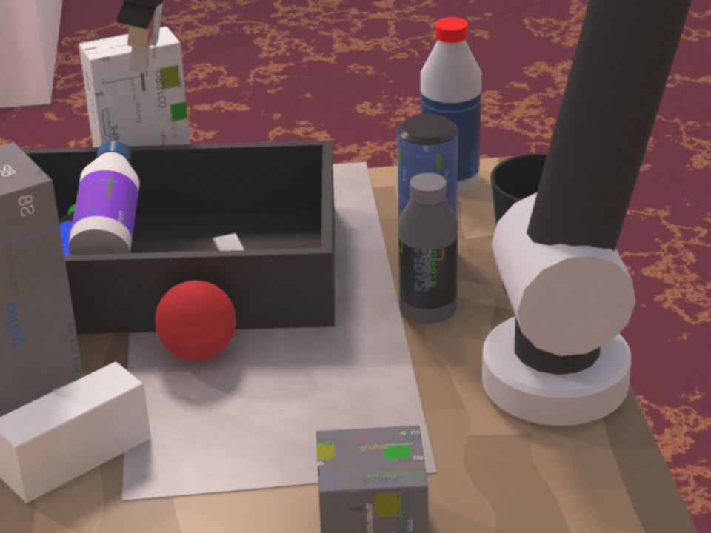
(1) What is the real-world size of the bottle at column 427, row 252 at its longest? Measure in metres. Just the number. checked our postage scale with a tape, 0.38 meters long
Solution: 0.132
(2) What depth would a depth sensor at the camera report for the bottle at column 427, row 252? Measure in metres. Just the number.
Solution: 1.234
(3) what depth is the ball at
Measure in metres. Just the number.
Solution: 1.194
